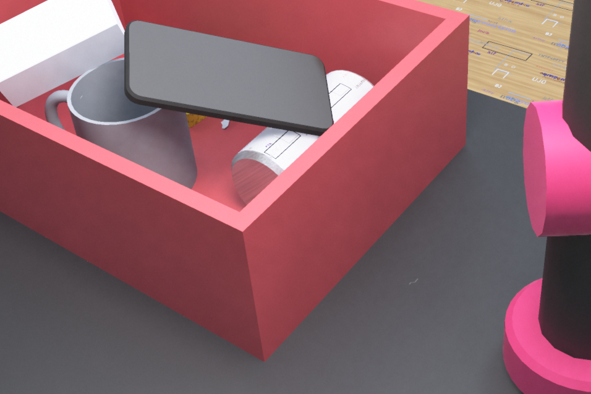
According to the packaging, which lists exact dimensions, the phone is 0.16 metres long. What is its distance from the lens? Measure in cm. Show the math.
True size = 16.0 cm (given)
Endpoints: (124, 59), (329, 97)
Apparent size = √((329 − 124)² + (97 − 59)²) = 208 px
Focal length ≈ 990 px
Depth = focal length × true size / apparent size = 990 × 16.0 / 208 = 76.2 cm
